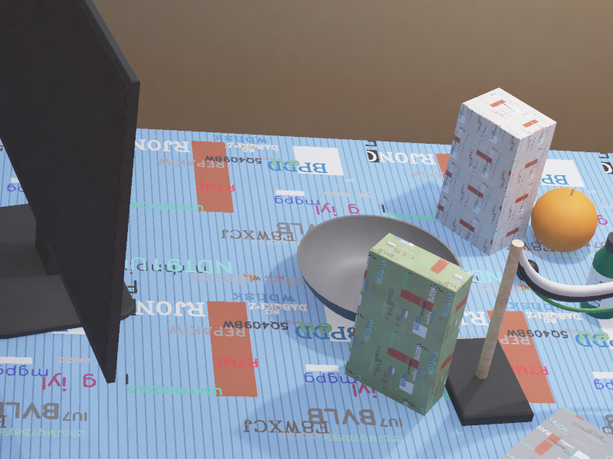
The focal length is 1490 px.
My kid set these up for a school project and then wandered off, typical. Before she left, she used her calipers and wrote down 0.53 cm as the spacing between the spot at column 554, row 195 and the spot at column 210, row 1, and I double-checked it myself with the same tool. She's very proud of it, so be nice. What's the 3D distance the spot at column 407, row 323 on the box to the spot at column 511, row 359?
Somewhere around 0.19 metres.
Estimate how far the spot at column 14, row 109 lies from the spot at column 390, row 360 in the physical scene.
My estimate is 0.49 metres.
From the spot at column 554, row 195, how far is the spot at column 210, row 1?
0.53 cm can't be right. It looks like about 0.53 metres.
